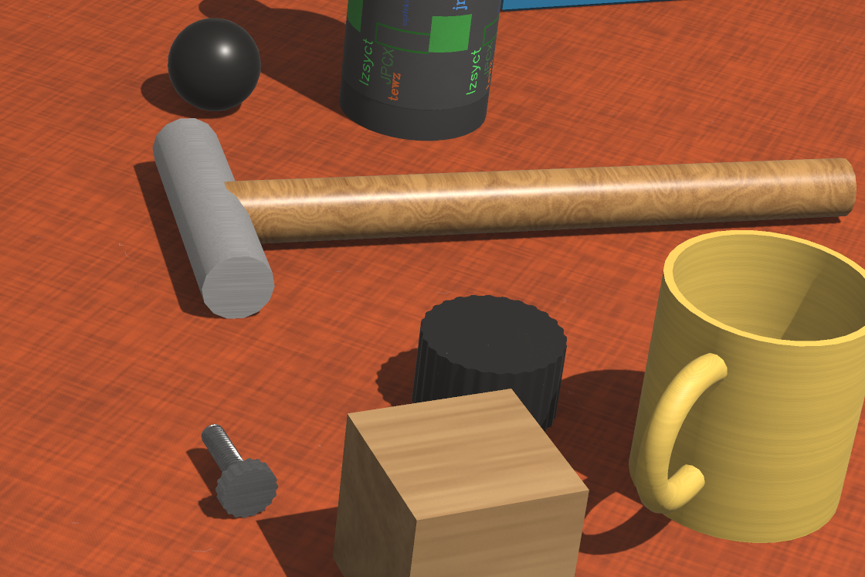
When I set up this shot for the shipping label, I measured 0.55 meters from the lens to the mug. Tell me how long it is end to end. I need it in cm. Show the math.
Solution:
Depth = 55.0 cm (as stated)
Edge pixels: (727, 539), (784, 235)
Size in the image = √((784 - 727)² + (539 - 235)²) = 309 px
Focal length ≈ 2190 px
Physical size = depth × size in the image / focal length = 55.0 × 309 / 2190 = 7.8 cm
